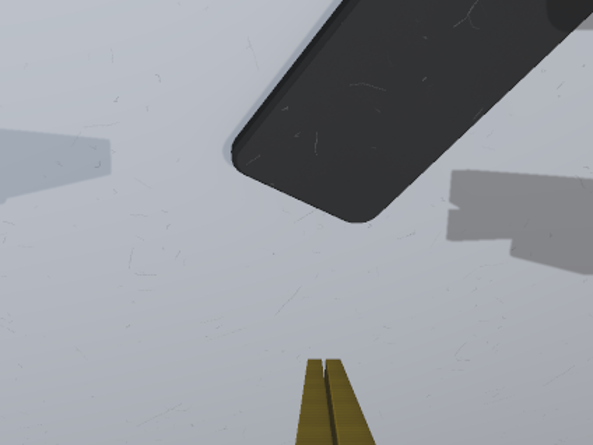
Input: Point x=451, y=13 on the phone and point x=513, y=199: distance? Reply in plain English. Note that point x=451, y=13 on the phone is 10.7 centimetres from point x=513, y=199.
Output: I get 10.7 centimetres.
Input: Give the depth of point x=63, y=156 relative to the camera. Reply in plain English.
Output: The depth is 21.8 centimetres.
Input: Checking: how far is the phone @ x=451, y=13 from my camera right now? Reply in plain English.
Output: The camera is 18.6 centimetres from the phone @ x=451, y=13.
